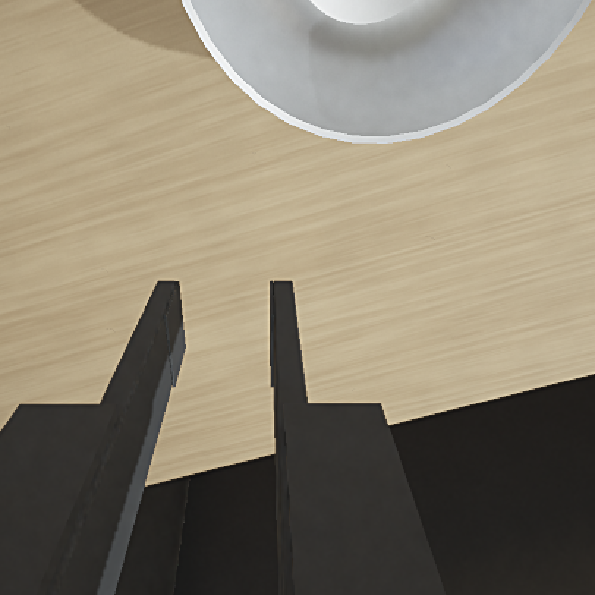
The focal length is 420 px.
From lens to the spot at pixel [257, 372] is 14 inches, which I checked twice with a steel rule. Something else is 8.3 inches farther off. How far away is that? 22.3 inches
